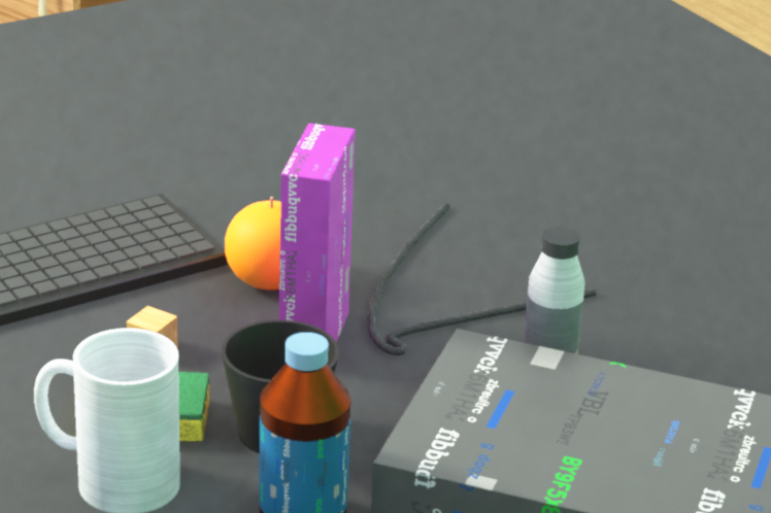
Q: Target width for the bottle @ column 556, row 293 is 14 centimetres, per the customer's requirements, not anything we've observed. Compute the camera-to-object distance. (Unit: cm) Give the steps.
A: True size: about 4.3 cm
Edges: (529, 286), (583, 291)
Apparent size = sqrt((583 - 529)^2 + (291 - 286)^2) = 54 px
Focal length: about 2060 px
Depth = focal length * true size / apparent size = 2060 * 4.3 / 54 = 164.0 cm
